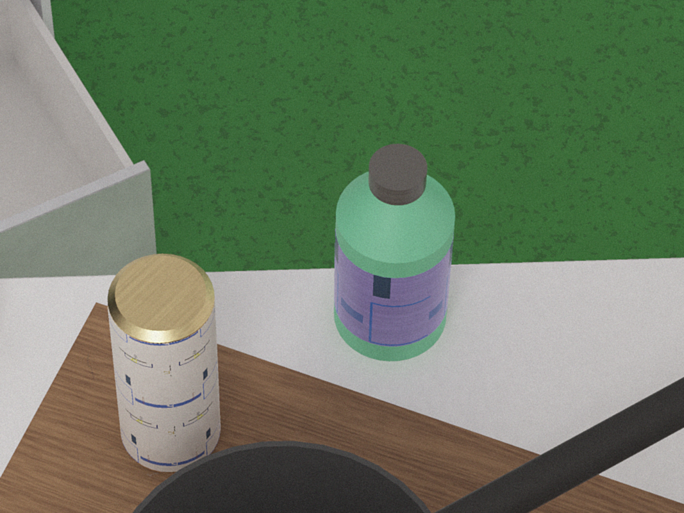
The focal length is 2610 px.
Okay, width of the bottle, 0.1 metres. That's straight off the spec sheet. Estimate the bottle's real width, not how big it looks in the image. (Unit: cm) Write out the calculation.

Actual size = 10.0 cm (given)
There's nothing to calculate: the width is 10.0 cm.
